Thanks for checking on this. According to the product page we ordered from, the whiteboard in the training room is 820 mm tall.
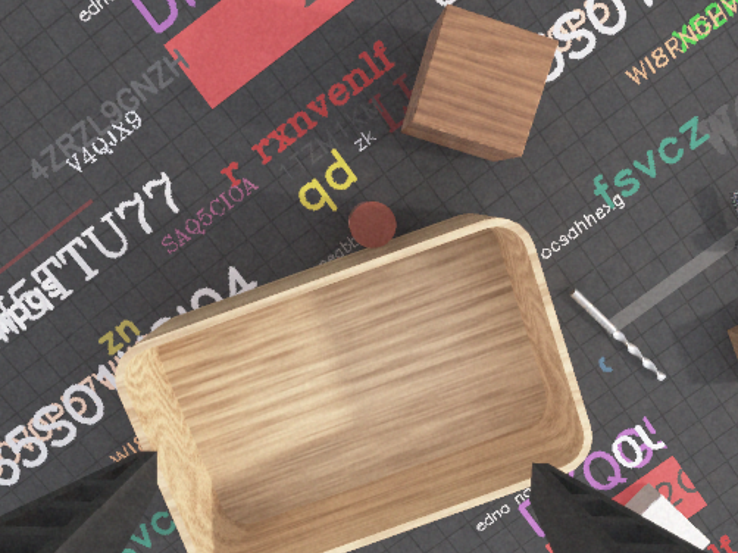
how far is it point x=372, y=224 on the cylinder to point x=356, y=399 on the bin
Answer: 91 mm.
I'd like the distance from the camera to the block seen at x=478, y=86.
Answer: 245 mm.
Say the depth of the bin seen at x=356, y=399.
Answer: 306 mm.
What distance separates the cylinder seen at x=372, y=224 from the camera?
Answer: 269 mm.
